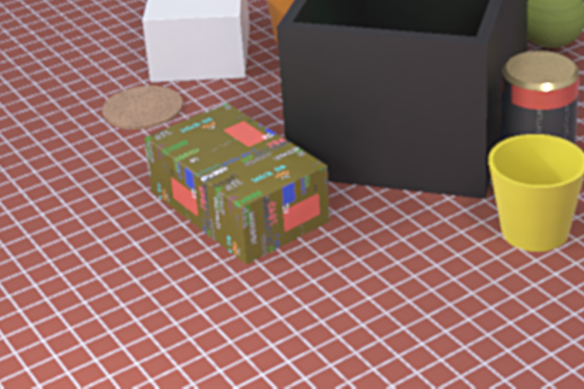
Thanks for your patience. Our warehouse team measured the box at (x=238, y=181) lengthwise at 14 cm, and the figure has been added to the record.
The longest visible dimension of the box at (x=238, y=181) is 14 cm.
